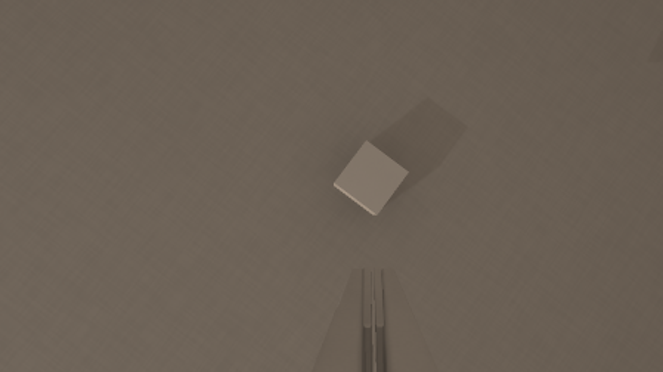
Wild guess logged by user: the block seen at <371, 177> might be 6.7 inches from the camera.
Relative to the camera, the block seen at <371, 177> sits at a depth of 8.6 inches.
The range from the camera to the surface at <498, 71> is 9.6 inches.
